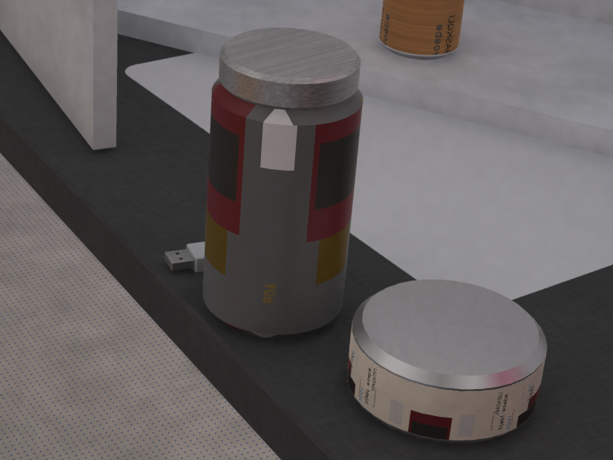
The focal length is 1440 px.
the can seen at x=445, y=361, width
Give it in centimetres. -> 8.2 cm
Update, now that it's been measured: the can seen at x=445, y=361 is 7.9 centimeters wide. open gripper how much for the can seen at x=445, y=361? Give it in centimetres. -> 7.9 cm
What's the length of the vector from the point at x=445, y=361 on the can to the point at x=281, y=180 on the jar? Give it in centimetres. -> 10.1 cm
